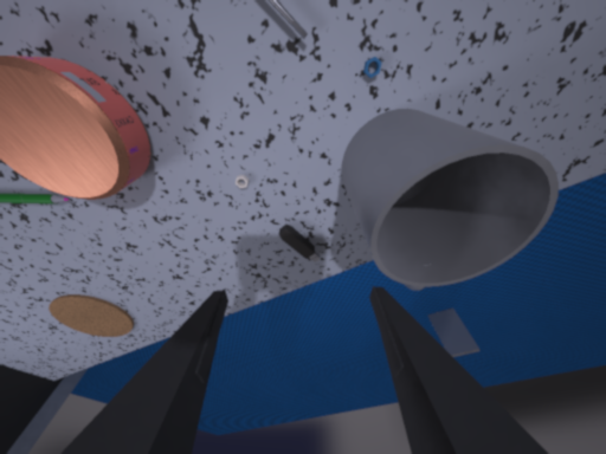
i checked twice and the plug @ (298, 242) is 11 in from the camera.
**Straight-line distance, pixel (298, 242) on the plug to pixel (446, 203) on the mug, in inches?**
6.6

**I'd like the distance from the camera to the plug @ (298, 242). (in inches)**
11

